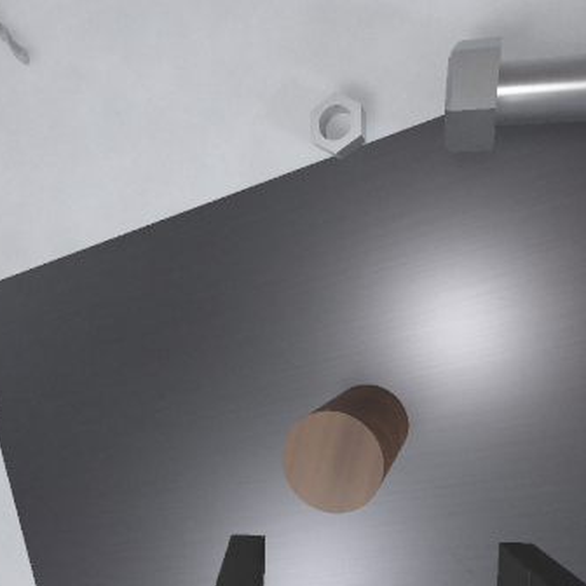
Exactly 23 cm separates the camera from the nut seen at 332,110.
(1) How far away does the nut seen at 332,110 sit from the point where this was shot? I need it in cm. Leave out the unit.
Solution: 23
